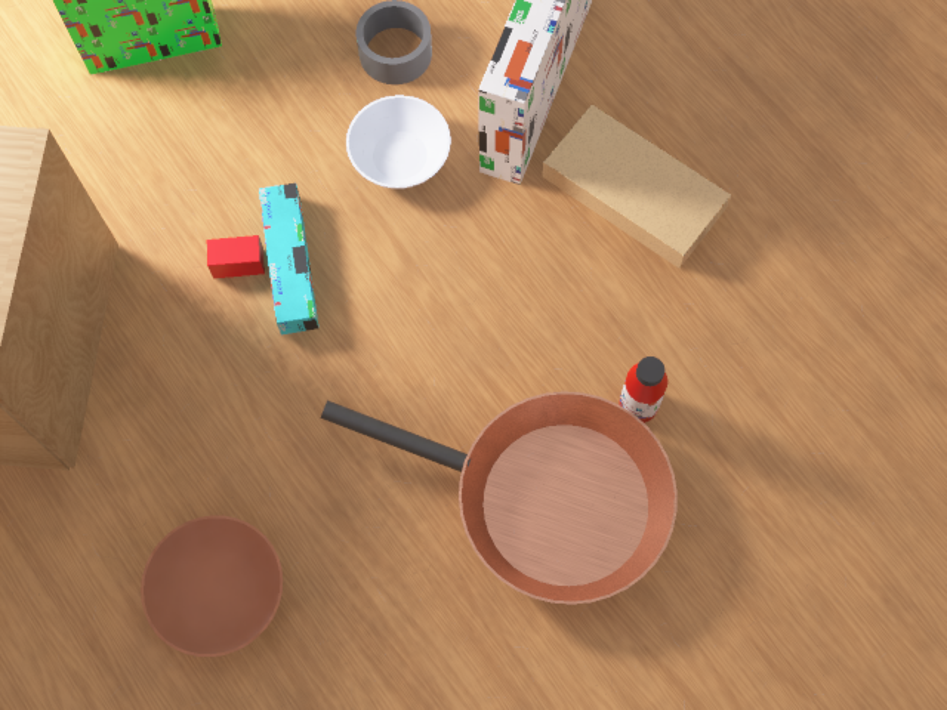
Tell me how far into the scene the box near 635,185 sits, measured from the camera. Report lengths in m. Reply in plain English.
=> Looks like 1.62 m.
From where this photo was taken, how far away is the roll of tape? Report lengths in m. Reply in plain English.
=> Estimated at 1.73 m.
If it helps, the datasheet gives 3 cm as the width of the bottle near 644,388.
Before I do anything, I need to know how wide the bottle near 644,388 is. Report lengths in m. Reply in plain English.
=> 0.03 m wide.
